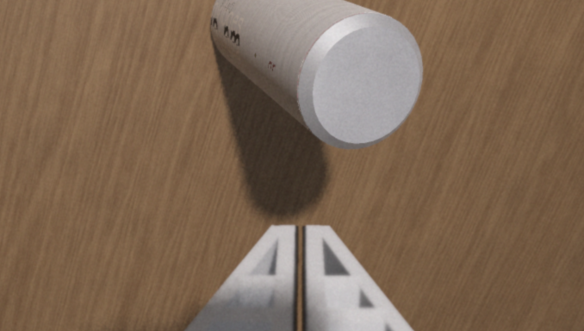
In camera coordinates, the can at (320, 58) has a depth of 211 millimeters.
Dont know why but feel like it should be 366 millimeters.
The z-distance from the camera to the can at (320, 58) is 211 millimeters.
